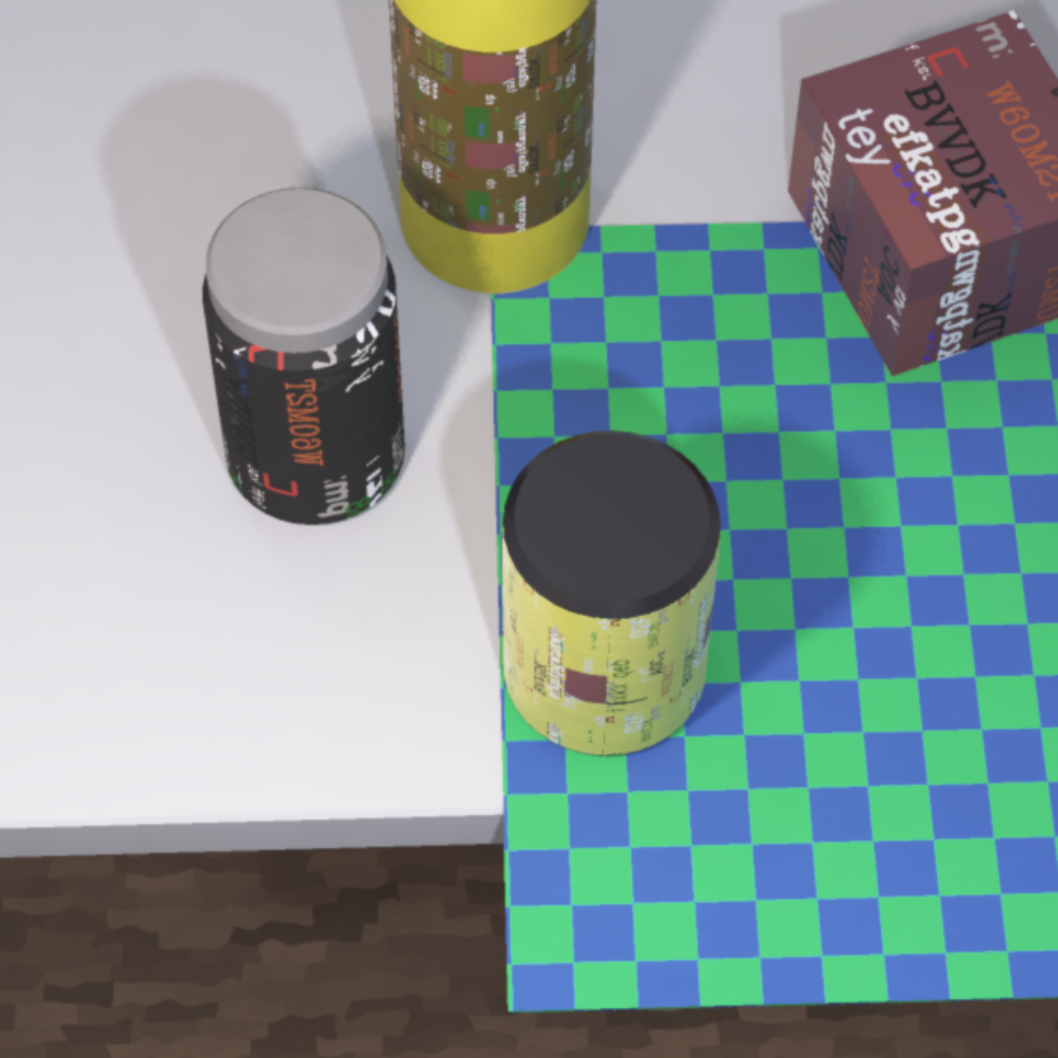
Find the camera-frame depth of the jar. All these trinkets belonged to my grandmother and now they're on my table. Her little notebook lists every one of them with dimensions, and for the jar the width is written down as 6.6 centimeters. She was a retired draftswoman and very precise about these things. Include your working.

Real size = 6.6 cm, as given
Opposite edges: (212, 361), (399, 351)
Apparent size = sqrt((399 - 212)^2 + (361 - 351)^2) = 187 px
Focal length: about 3170 px
Distance = focal length * real size / apparent size = 3170 * 6.6 / 187 = 111.9 cm
